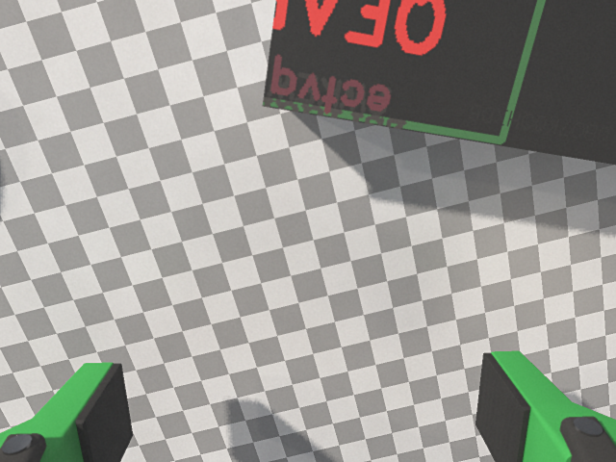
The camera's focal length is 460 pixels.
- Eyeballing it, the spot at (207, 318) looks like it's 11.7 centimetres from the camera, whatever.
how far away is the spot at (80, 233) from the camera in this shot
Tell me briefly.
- Looks like 12.4 centimetres.
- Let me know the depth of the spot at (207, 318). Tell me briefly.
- 13.3 centimetres or so.
